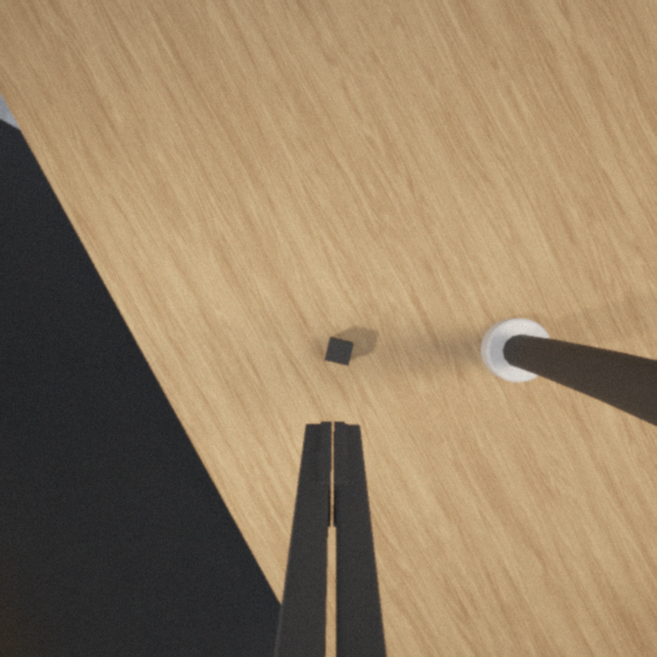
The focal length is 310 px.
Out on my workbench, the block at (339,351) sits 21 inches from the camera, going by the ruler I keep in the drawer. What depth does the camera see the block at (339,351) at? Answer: 21 inches
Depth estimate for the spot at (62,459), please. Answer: 26 inches
